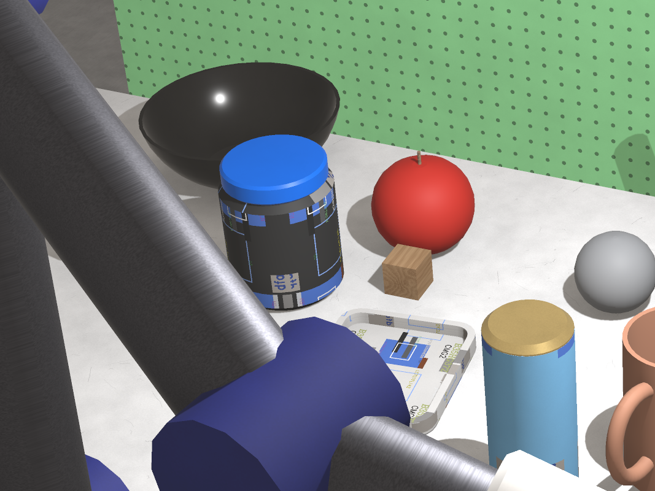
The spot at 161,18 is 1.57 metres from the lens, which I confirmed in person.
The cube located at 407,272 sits 1.02 metres from the camera.
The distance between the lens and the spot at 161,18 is 1.57 metres.
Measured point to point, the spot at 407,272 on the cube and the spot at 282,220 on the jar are 0.08 metres apart.
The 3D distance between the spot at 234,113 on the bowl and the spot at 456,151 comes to 0.33 metres.
